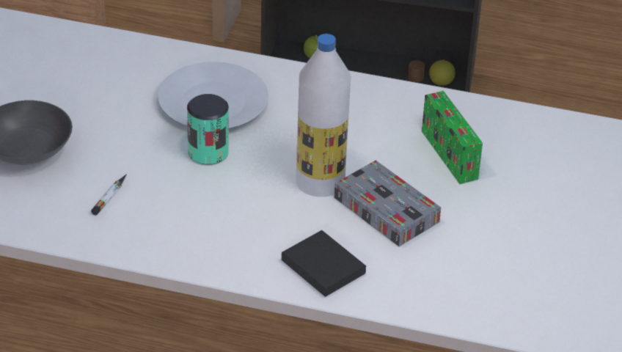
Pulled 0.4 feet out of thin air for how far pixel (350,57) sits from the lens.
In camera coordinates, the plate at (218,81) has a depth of 10.6 feet.
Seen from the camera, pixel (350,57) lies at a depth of 14.4 feet.
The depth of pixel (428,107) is 10.1 feet.
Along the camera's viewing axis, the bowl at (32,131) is 10.2 feet out.
